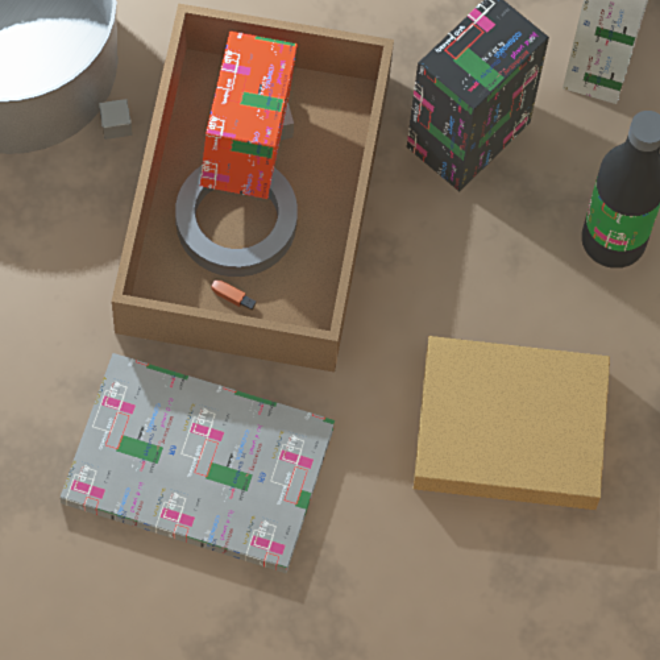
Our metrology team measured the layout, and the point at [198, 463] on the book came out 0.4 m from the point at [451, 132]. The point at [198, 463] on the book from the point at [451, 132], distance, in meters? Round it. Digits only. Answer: 0.4
